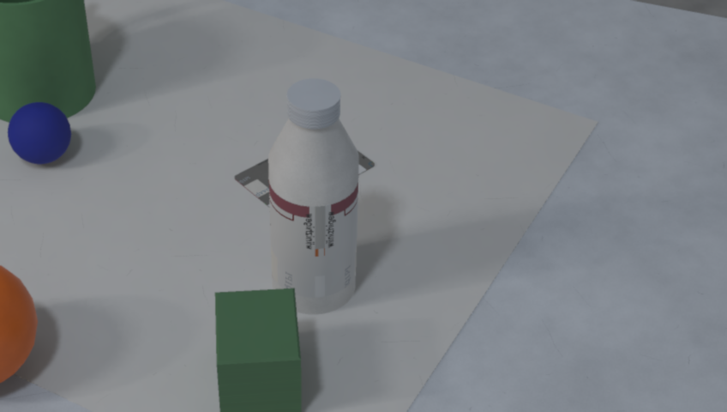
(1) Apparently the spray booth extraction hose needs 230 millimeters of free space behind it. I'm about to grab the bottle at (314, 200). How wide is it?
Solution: 52 millimeters
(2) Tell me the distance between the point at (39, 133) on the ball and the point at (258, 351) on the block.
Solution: 263 millimeters
